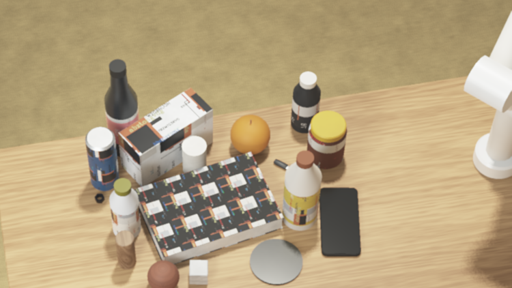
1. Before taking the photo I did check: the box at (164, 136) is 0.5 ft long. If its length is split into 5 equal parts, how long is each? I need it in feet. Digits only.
0.1
